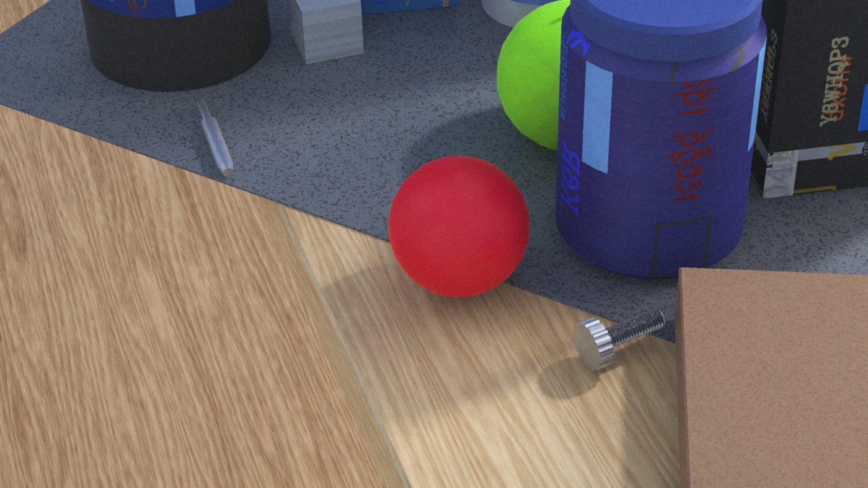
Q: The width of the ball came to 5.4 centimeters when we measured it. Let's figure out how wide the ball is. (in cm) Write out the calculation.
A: True size: about 5.4 cm (given)
No estimate is needed, so the answer is 5.4 cm.
